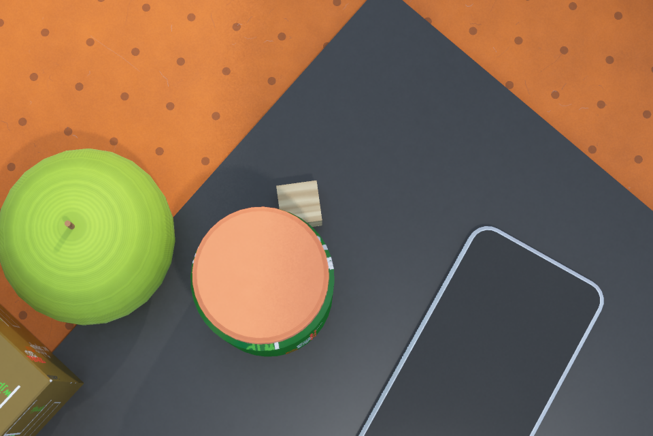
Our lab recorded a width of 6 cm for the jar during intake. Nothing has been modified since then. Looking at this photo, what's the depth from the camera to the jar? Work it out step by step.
Real size ≈ 6.0 cm (your figure)
Opposite edges: (191, 272), (332, 290)
Apparent size = √((332 - 191)² + (290 - 272)²) = 142 px
Focal length ≈ 1370 px
Depth = focal length · real size / apparent size = 1370 · 6.0 / 142 = 57.9 cm
